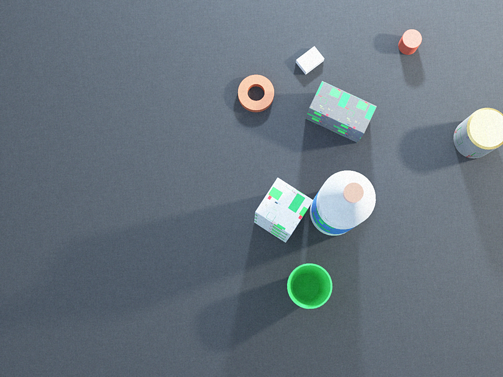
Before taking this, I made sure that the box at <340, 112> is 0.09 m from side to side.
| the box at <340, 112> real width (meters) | 0.09 |
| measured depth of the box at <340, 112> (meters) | 1.34 |
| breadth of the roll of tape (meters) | 0.06 |
